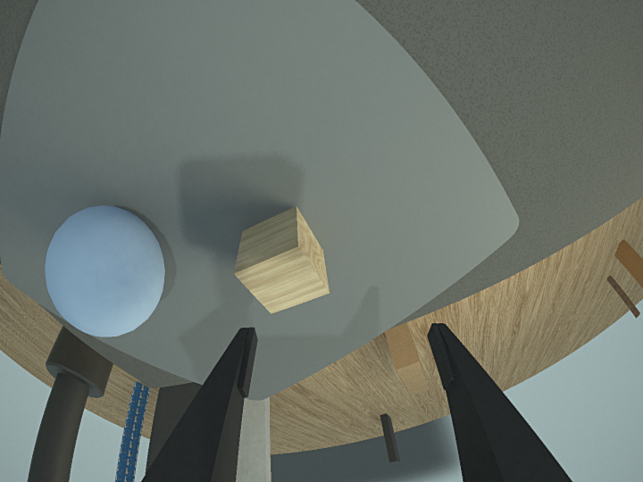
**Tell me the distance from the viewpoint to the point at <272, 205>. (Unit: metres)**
0.144

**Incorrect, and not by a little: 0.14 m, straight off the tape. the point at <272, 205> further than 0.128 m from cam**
yes

